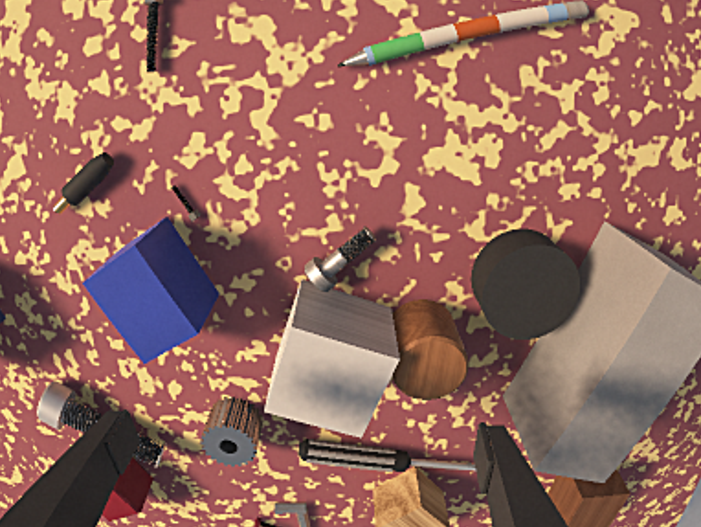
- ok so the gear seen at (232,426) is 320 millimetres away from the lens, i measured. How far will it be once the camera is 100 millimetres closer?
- 220 millimetres
